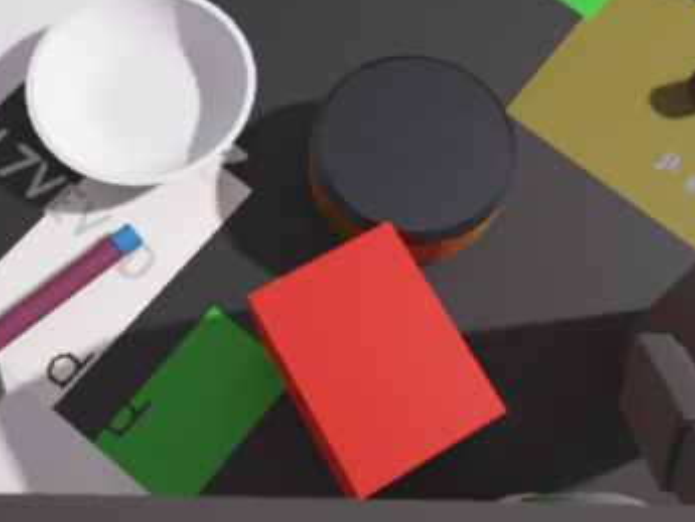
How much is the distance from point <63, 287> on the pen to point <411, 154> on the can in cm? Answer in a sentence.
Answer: That's roughly 15 cm.
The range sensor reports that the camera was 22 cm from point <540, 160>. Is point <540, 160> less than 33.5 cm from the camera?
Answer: Yes
